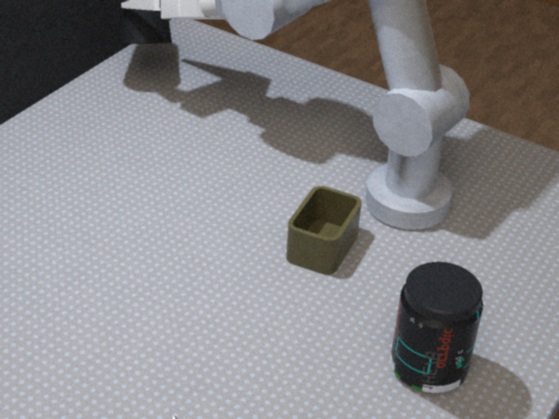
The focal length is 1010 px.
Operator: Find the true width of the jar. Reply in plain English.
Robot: My estimate is 3.2 inches.
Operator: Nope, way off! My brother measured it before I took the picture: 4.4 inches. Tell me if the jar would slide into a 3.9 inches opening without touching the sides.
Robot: nope
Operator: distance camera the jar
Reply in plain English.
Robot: It's 54.6 inches away.
